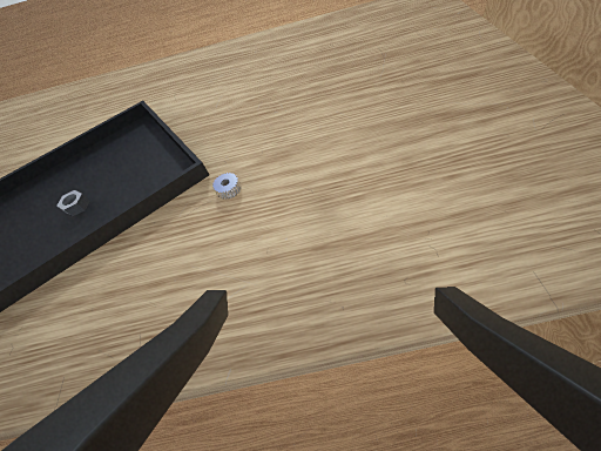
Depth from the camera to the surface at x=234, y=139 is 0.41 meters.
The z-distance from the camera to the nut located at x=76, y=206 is 0.37 meters.
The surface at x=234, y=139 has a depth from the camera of 0.41 meters.
